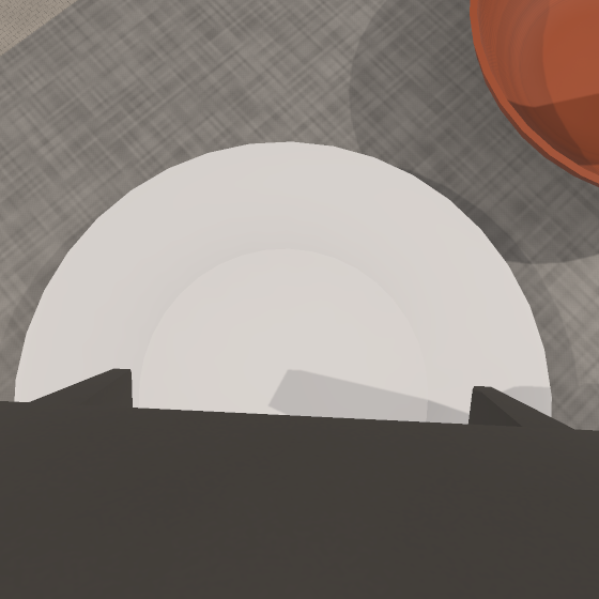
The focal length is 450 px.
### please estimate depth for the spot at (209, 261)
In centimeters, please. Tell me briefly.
About 18.9 cm.

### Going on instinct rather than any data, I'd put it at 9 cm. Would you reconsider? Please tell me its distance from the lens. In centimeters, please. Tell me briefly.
Roughly 18.9 cm.

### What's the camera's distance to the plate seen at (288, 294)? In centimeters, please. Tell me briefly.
Approximately 18.8 cm.

